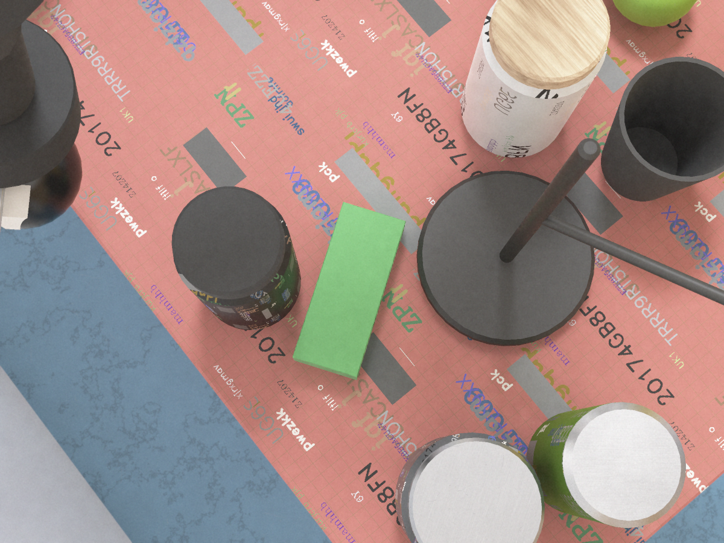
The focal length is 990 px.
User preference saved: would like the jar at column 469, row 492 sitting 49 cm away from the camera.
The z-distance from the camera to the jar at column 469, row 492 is 53.8 cm.
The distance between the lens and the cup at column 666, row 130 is 67.6 cm.
